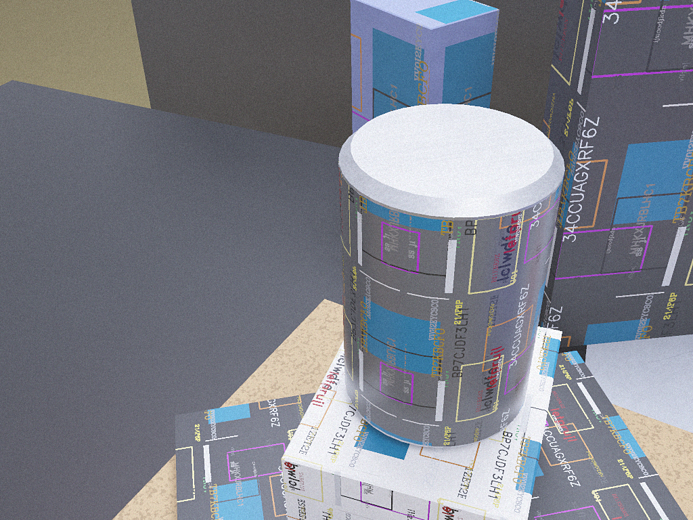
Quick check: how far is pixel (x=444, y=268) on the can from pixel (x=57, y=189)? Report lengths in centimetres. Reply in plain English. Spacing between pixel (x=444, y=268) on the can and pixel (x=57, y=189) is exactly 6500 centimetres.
It looks closer to 59.9 centimetres, so I'd double-check that 6500 centimetres.
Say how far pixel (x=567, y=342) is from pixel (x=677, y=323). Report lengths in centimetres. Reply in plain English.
I get 8 centimetres.
